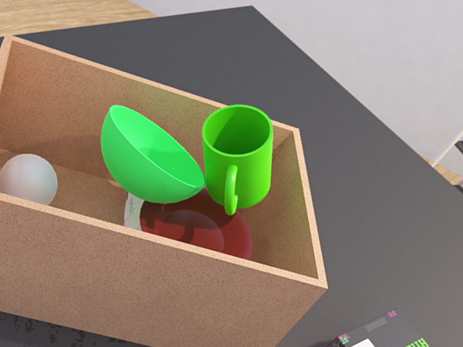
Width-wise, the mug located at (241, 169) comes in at 0.072 metres.
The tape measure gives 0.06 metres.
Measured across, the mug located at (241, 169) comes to 0.06 metres.
